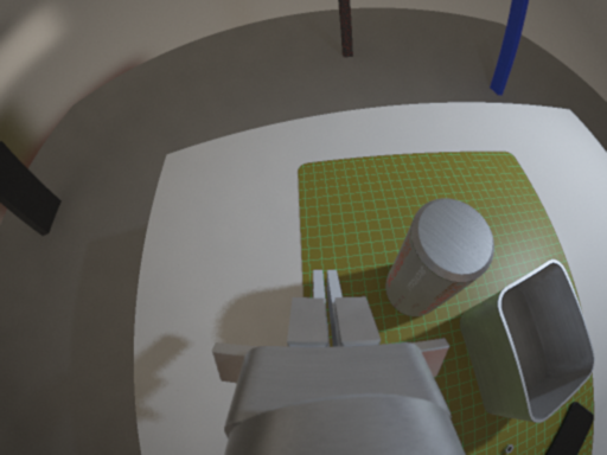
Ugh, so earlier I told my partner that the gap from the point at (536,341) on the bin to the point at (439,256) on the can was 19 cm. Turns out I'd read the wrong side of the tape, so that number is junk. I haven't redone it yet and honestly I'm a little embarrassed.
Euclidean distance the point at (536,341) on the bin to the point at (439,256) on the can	22 cm.
